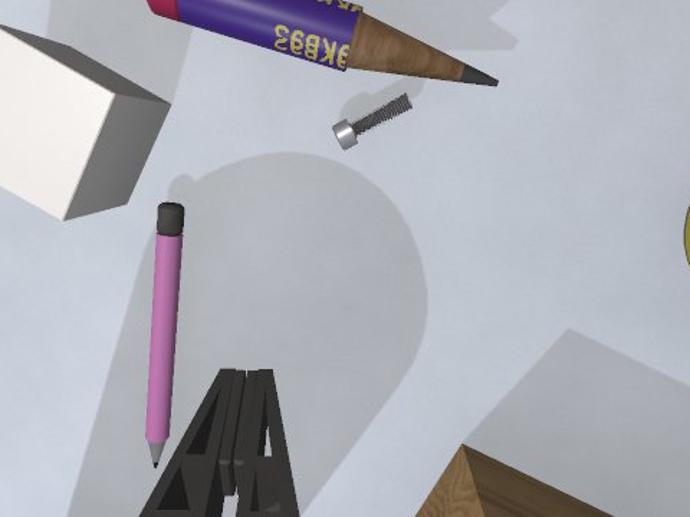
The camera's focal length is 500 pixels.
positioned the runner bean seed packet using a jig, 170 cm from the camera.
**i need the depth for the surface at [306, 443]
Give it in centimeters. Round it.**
Estimated at 17 cm.

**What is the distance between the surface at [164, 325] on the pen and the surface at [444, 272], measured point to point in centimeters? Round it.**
It's about 9 cm.

